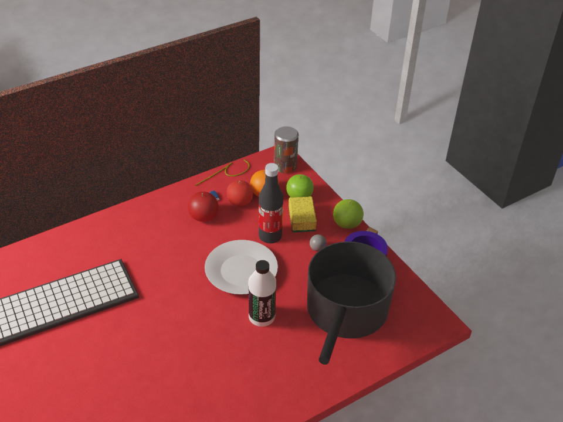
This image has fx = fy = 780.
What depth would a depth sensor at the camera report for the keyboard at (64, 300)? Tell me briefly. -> The camera is 1.82 m from the keyboard at (64, 300).
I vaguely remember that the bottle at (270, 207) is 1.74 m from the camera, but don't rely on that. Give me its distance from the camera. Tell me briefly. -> Around 1.9 m.
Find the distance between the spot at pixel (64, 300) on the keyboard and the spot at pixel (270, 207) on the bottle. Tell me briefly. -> approx 0.53 m
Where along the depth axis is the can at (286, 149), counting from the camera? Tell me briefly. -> Roughly 2.12 m.
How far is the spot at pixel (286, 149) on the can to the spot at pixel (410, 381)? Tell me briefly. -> Around 0.95 m.
